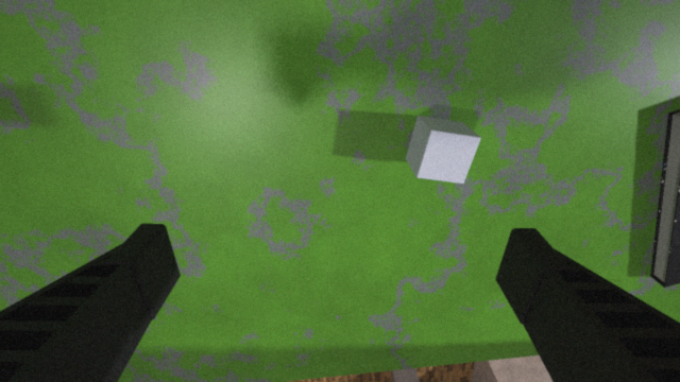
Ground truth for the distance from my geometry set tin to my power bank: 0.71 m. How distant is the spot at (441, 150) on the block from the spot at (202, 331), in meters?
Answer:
About 0.25 m.
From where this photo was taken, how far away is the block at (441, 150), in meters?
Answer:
About 0.181 m.
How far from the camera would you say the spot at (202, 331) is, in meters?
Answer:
About 0.285 m.
